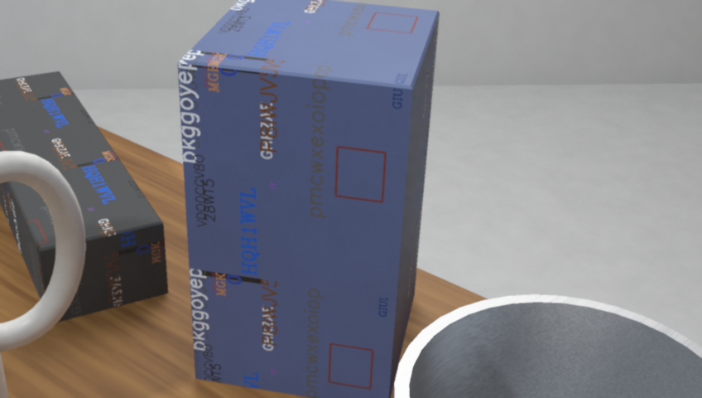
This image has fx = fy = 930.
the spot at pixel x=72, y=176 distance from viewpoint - 16 inches
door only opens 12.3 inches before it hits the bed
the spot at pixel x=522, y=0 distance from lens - 104.5 inches
